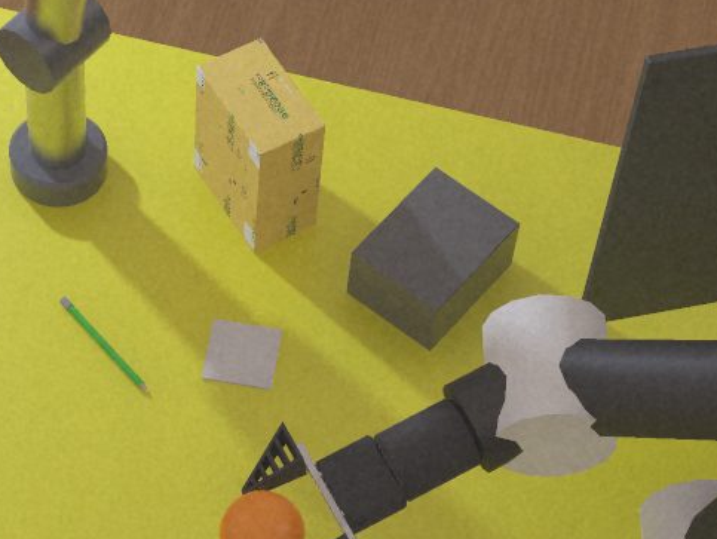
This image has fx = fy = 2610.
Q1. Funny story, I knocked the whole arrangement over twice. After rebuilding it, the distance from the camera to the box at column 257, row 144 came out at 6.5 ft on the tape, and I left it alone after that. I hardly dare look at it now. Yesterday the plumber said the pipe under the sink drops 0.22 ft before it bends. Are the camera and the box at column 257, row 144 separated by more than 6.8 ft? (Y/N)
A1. N

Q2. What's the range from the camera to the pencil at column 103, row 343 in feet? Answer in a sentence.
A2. That's 6.6 ft.

